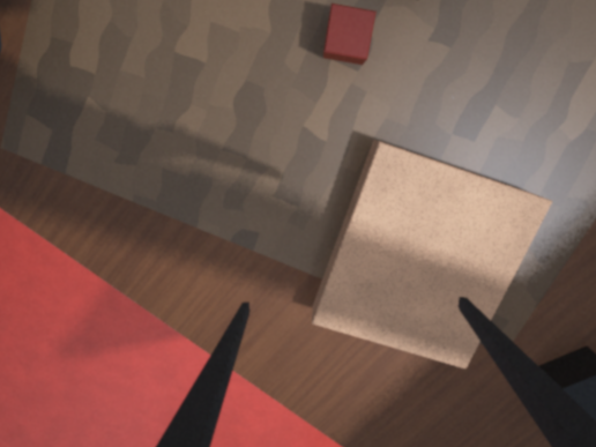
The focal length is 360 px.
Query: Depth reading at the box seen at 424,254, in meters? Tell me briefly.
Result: Maybe 0.246 meters.
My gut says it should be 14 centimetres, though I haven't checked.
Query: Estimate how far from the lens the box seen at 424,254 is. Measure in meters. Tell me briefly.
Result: About 0.246 meters from the camera.
